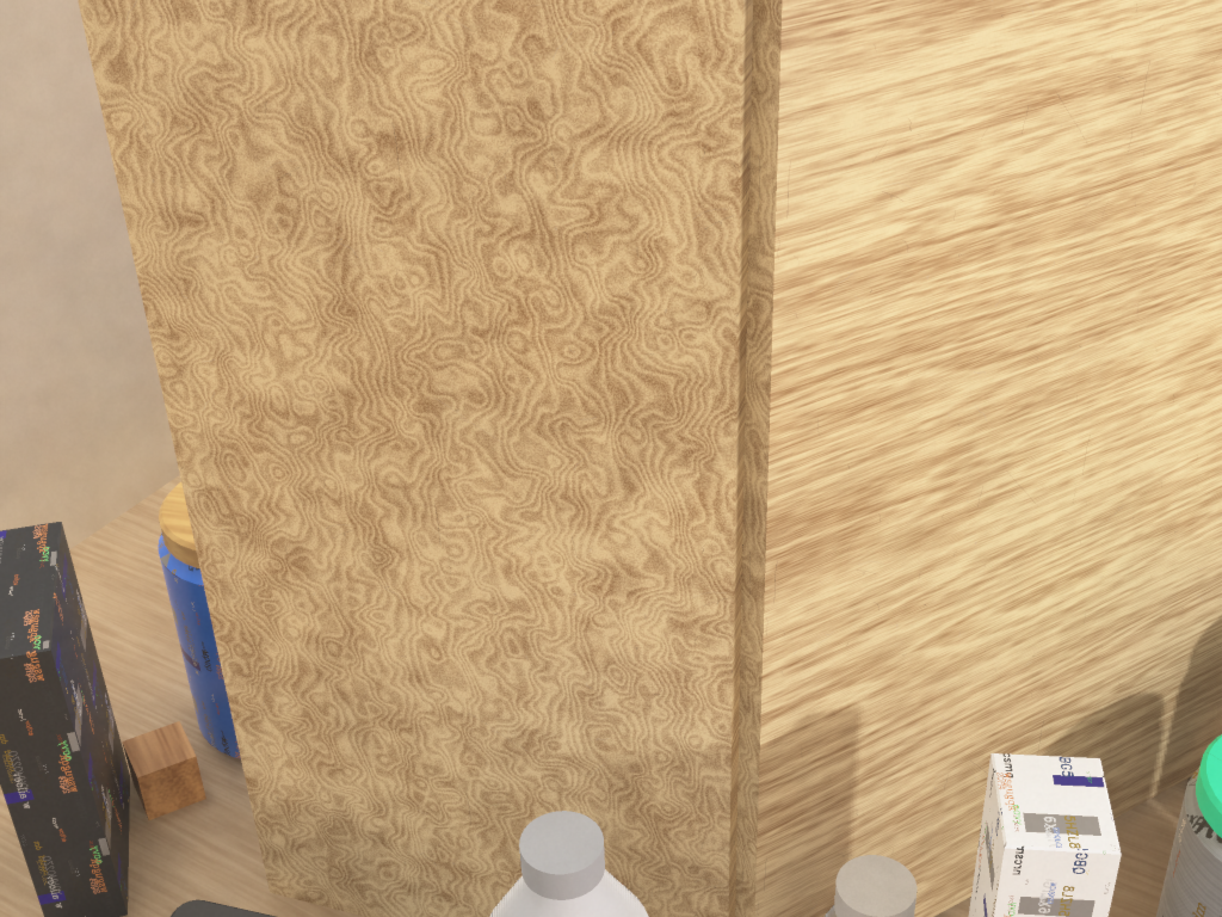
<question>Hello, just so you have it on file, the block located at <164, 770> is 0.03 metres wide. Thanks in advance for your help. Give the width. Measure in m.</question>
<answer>0.03 metres</answer>
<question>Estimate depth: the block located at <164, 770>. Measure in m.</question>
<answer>0.75 metres</answer>
